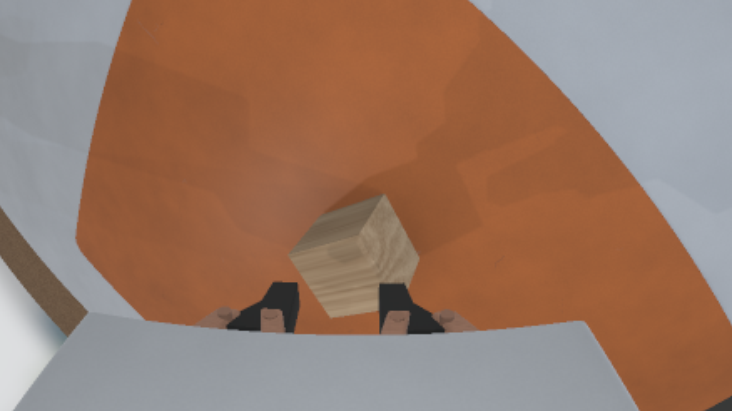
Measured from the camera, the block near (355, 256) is 14.7 cm away.
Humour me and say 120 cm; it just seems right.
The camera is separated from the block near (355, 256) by 14.7 cm.
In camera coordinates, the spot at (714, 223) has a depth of 12.6 cm.
